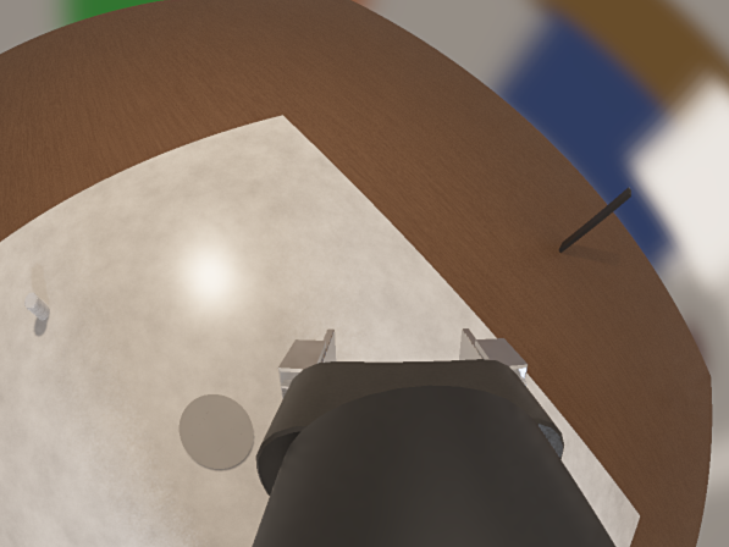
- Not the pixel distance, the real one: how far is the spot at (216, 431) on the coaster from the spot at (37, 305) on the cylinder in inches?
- About 11 inches
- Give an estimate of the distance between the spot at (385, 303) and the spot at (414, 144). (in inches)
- About 75.5 inches
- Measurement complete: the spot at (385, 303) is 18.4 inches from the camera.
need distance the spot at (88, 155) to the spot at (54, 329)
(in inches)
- About 61 inches
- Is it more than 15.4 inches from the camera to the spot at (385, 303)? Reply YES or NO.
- YES
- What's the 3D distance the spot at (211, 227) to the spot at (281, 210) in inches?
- About 4.5 inches
